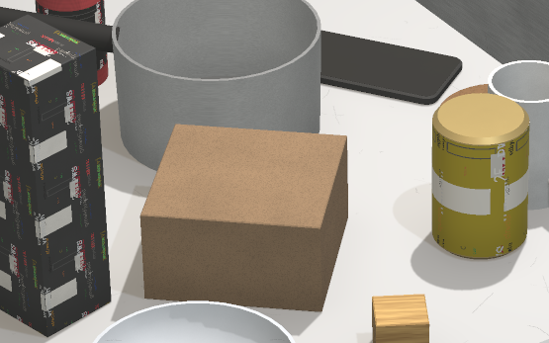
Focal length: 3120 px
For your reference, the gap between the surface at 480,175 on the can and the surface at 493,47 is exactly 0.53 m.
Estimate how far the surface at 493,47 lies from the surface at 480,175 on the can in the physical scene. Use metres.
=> 0.53
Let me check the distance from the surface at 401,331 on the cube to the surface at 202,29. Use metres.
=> 0.35
